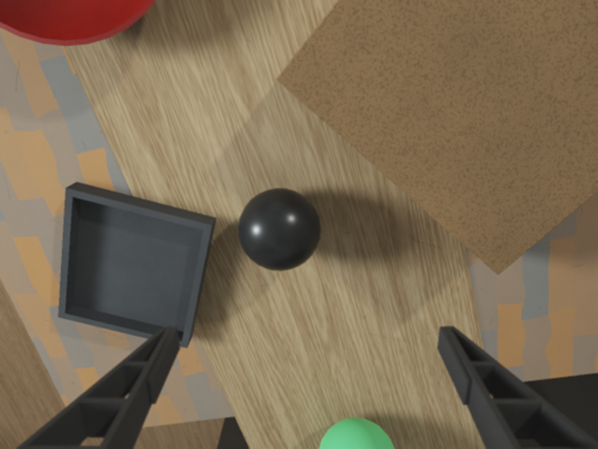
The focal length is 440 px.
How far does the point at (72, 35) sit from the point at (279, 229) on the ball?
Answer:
Somewhere around 169 millimetres.
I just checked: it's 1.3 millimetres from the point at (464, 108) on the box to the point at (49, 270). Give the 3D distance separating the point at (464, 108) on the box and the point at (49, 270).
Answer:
1.3 millimetres can't be right. It looks like about 331 millimetres.
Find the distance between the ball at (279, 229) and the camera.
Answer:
Maybe 272 millimetres.
